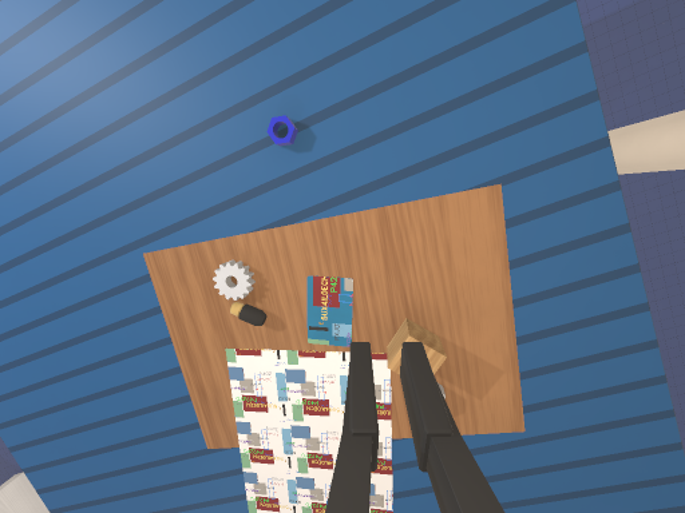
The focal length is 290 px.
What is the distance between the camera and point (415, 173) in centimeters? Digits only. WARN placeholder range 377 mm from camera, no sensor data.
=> 30.2
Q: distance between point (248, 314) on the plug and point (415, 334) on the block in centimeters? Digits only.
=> 19
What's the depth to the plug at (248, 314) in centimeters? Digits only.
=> 34.2
